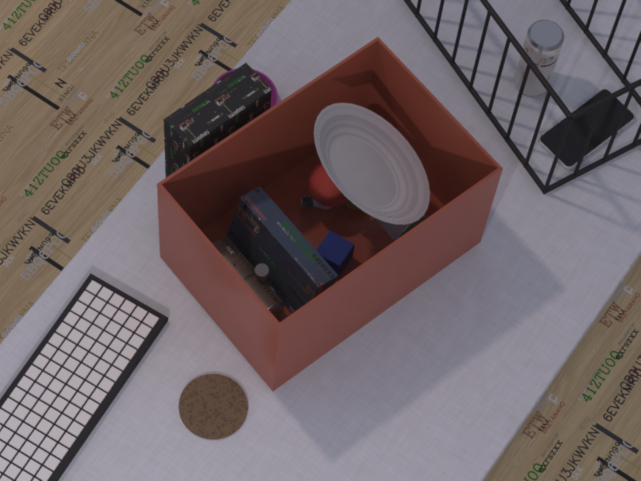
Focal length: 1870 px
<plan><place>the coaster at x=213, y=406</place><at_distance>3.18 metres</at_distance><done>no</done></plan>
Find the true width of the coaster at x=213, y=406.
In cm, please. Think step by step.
Depth ~ 256.4 cm
Edge pixels: (178, 406), (247, 406)
Size in pixels = 247 - 178 = 69 px
Physical size = depth * size in pixels / focal length = 256.4 * 69 / 1870 = 9.5 cm
